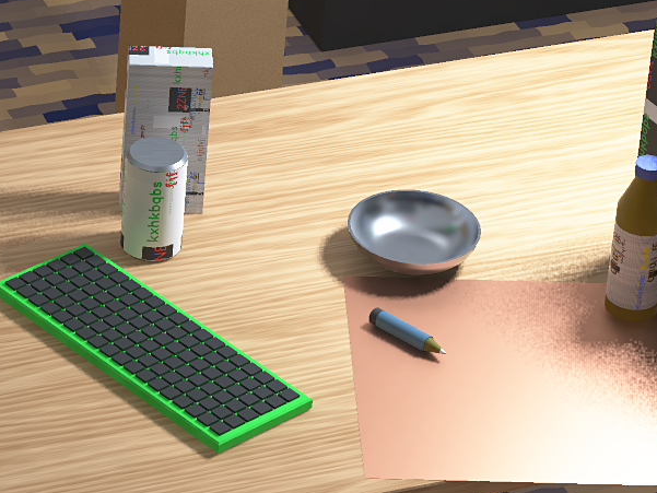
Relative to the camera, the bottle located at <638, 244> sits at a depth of 502cm.
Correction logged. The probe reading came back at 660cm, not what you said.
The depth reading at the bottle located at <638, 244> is 660cm.
